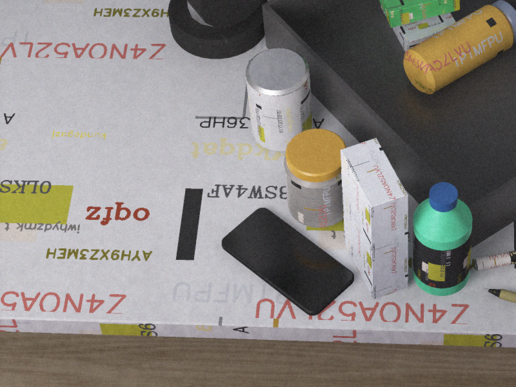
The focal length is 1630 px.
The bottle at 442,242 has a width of 0.06 m.
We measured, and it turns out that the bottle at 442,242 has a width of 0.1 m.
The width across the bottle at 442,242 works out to 0.1 m.
